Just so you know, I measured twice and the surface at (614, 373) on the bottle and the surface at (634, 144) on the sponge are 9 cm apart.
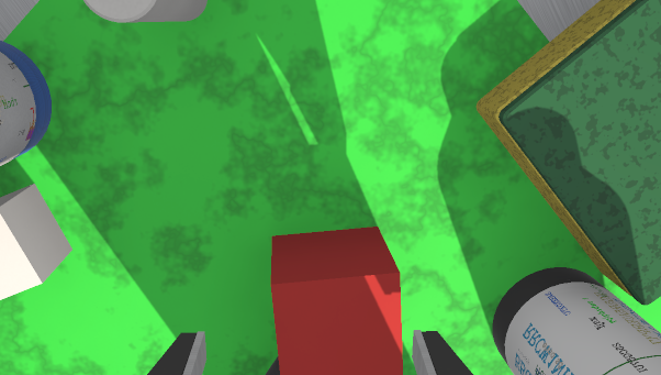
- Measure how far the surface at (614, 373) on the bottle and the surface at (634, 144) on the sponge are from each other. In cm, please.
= 9
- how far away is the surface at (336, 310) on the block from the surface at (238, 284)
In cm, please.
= 6.7
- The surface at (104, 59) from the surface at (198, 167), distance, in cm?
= 6
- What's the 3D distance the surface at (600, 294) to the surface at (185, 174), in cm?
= 19.6
